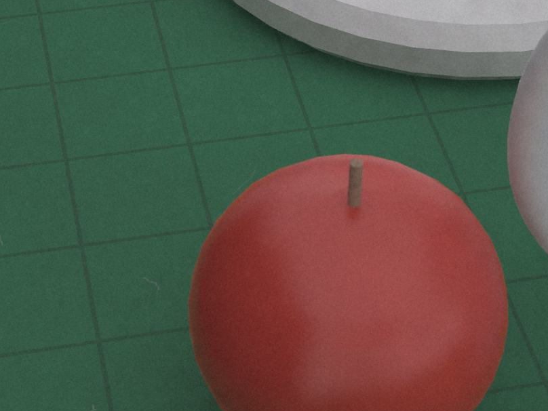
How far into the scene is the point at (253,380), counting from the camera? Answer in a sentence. Relative to the camera, the point at (253,380) sits at a depth of 30.9 cm.
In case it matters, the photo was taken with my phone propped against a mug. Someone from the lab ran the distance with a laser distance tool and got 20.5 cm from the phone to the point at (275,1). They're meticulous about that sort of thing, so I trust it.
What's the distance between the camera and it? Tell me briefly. The camera depth at the point at (275,1) is 20.5 cm.
